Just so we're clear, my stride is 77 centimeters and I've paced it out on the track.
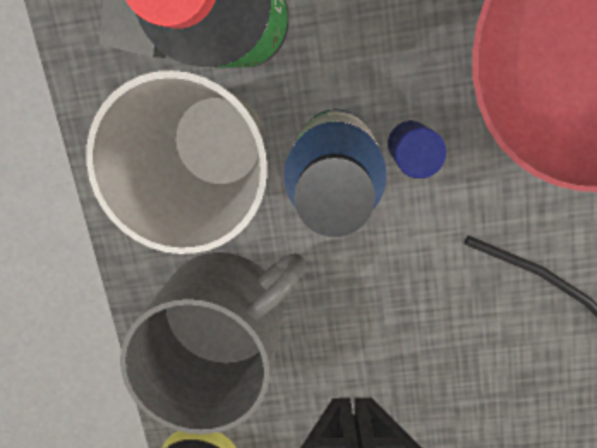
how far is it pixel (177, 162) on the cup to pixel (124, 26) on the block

8.1 centimeters

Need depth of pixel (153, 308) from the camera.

30 centimeters

